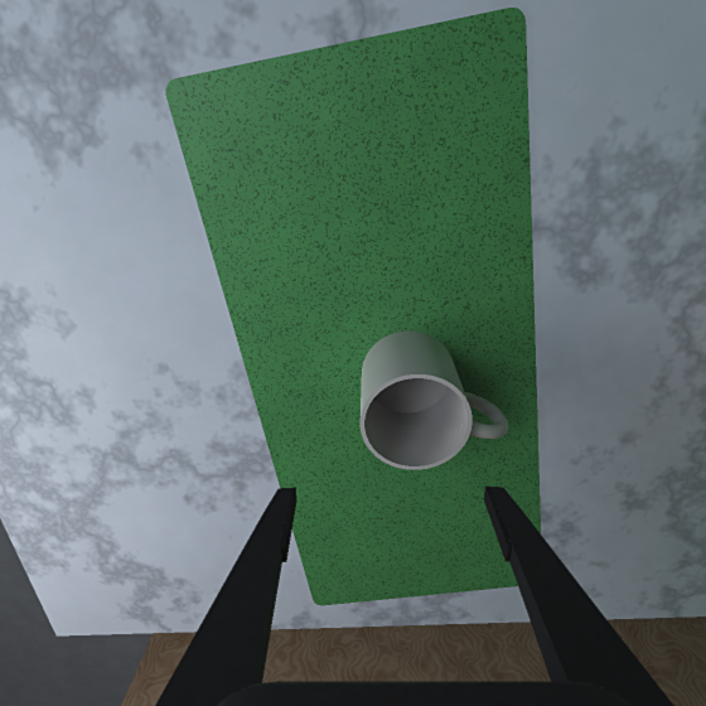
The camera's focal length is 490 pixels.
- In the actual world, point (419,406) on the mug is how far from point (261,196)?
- 20.7 cm
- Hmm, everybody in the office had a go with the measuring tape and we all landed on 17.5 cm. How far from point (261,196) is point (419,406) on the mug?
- 17.5 cm
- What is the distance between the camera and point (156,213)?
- 30.1 cm
